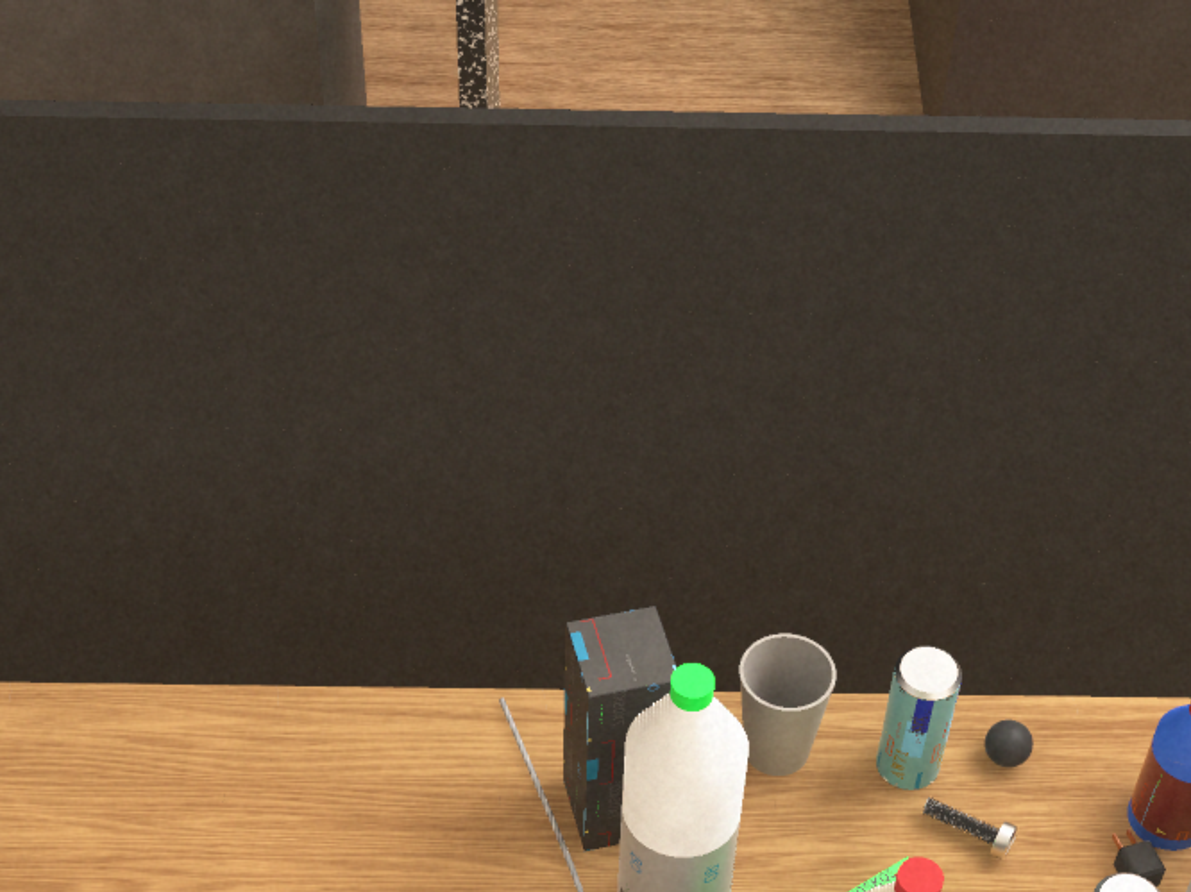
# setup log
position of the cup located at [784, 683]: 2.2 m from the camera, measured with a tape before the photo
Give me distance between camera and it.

2.2 m

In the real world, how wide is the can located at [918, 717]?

About 0.06 m

